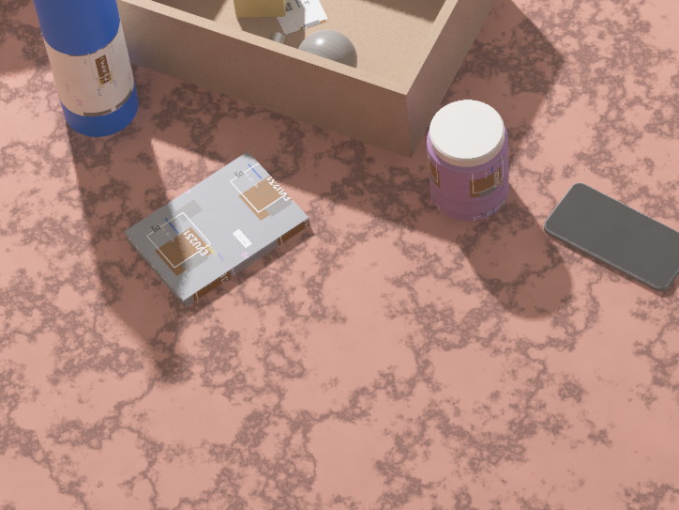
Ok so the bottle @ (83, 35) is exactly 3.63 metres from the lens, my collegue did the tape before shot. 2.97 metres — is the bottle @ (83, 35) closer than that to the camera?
no
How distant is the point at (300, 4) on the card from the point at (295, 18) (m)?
0.03 metres
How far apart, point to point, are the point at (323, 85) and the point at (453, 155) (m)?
0.25 metres
